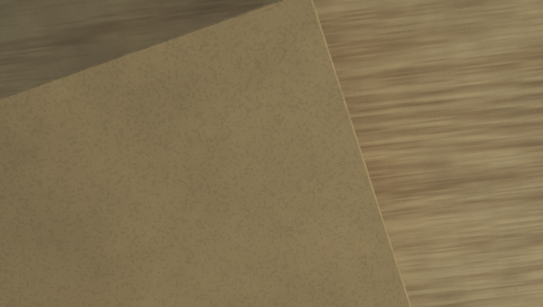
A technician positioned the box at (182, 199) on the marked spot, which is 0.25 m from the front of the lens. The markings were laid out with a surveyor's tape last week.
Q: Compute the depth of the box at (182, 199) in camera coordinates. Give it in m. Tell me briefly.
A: Based on your figure, 0.25 m.
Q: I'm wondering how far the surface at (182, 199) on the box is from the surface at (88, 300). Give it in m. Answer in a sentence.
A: It comes to 0.086 m.
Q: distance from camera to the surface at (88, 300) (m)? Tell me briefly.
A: 0.269 m.
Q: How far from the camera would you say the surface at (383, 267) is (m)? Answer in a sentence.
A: The depth is 0.252 m.
